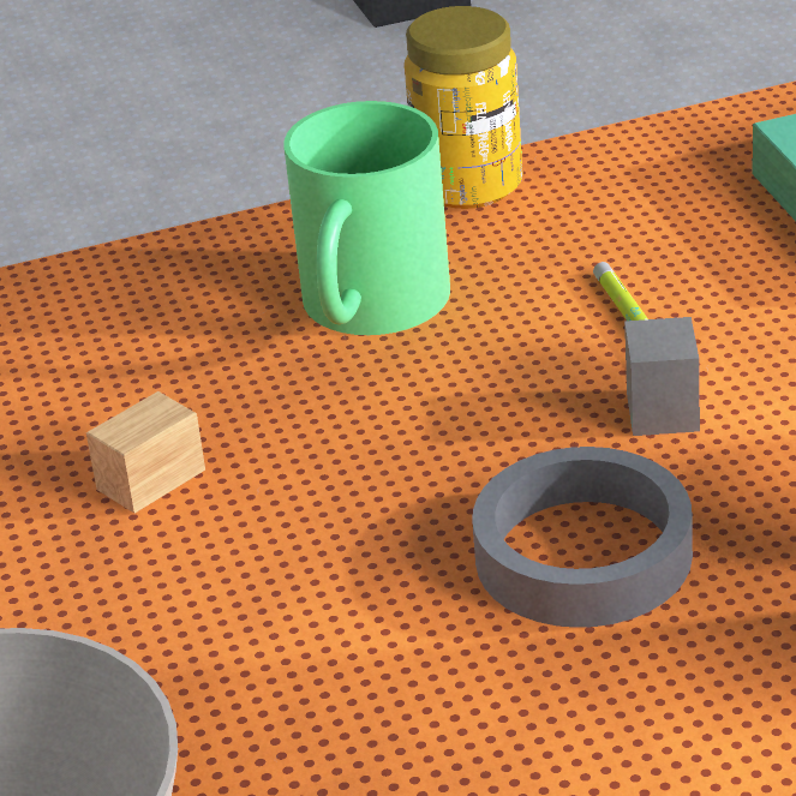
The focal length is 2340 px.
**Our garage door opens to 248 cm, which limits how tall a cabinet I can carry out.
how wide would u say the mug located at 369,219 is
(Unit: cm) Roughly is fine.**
That'd be about 7 cm.

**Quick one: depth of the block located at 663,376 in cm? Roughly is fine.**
It's about 109 cm away.

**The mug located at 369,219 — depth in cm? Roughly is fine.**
Its depth is about 115 cm.

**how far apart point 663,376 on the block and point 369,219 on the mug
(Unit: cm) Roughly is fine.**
17 cm

